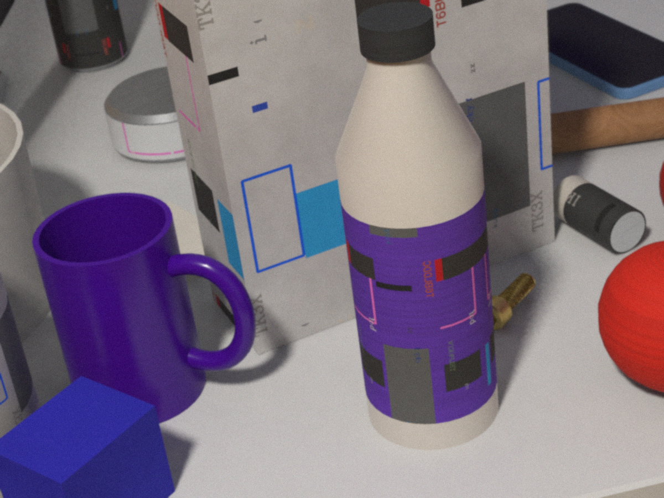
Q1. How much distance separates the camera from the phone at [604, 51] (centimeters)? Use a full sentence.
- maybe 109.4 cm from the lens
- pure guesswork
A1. The distance from the camera to the phone at [604, 51] is 91.5 centimetres.

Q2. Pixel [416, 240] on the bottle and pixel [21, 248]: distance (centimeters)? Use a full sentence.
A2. Measured point to point, pixel [416, 240] on the bottle and pixel [21, 248] are 25.3 centimetres apart.

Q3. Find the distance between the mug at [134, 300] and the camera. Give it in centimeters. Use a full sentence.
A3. The z-distance from the camera to the mug at [134, 300] is 59.9 centimetres.

